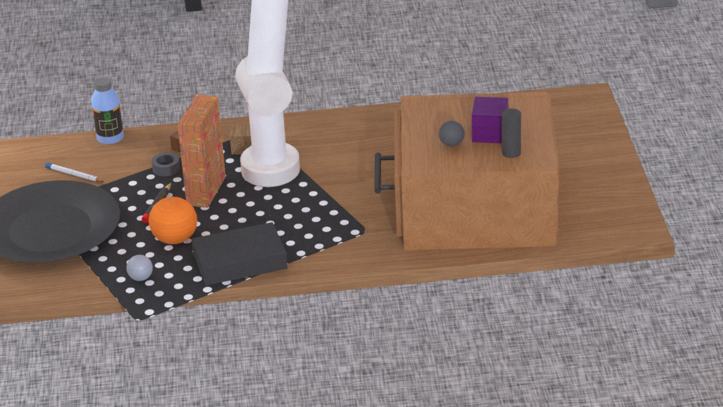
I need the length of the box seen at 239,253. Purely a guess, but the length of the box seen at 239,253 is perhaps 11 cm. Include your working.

Distance from the camera ≈ 322.6 cm
Endpoints: (196, 262), (282, 244)
Span in the image = √((282 − 196)² + (262 − 244)²) = 88 px
Focal length ≈ 1970 px
Physical span = distance from the camera × span in the image ÷ focal length = 322.6 × 88 ÷ 1970 = 14.4 cm
